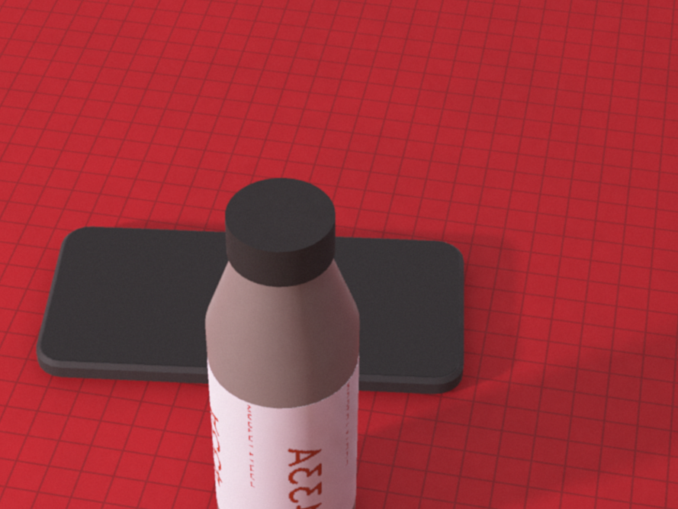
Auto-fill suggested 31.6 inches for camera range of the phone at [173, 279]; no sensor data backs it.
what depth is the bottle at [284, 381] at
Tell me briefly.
About 18.5 inches from the camera.

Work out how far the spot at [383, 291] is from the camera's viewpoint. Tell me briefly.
The depth is 24.2 inches.

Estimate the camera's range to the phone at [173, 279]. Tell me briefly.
Its depth is about 24.3 inches.

